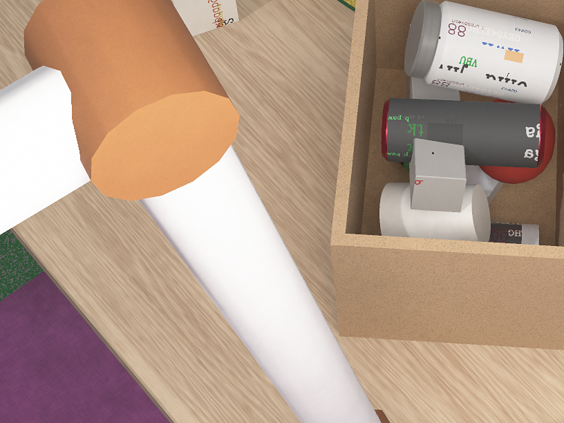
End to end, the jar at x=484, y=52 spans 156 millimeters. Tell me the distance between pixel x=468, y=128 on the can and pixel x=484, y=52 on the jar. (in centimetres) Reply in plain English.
It comes to 7.7 centimeters.
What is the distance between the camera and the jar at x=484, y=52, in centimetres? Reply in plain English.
132.1 centimeters.
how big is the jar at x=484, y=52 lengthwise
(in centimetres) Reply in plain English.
The answer is 15.6 centimeters.
